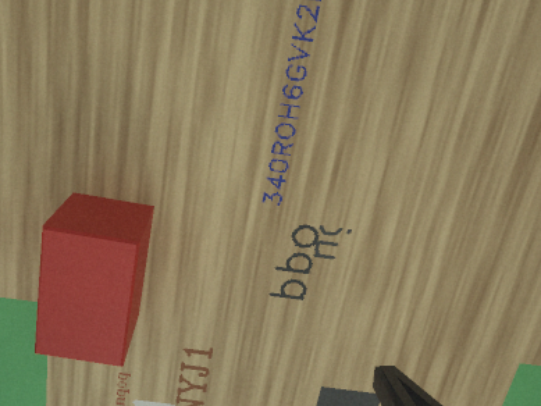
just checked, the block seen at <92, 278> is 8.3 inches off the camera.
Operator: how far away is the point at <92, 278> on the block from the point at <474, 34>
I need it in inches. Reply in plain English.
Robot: Straight line: 8.6 inches.
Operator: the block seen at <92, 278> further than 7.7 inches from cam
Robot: Yes
